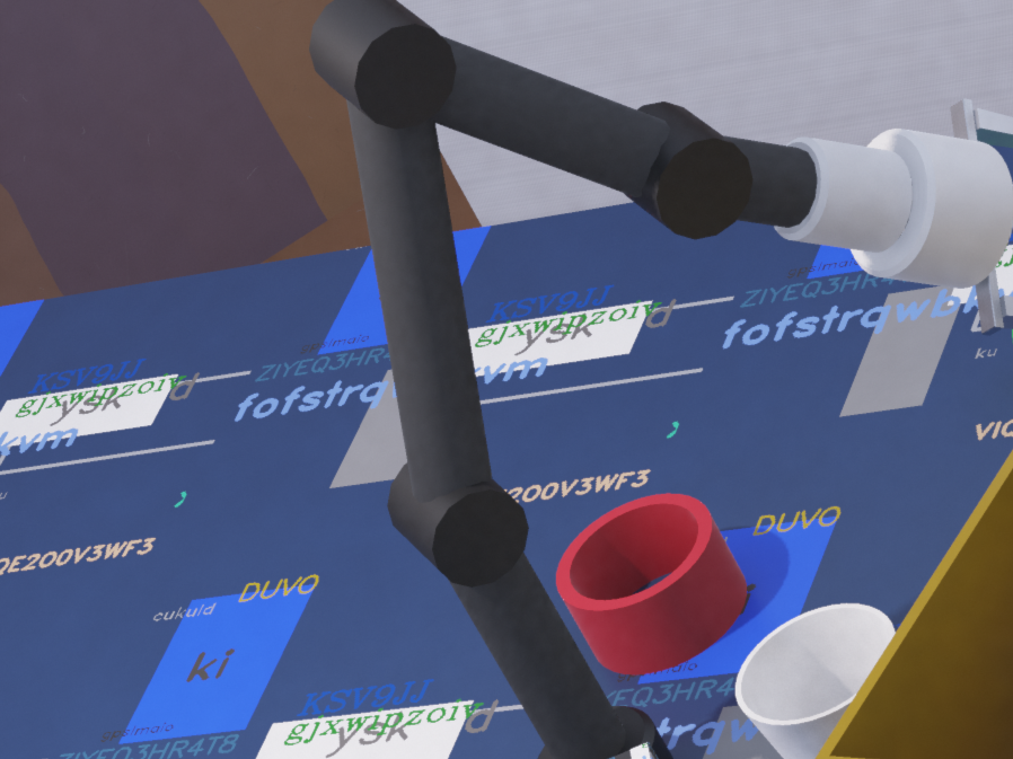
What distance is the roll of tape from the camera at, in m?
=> 2.79
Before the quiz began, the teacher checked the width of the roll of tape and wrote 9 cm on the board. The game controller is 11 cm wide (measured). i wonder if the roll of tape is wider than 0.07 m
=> Yes
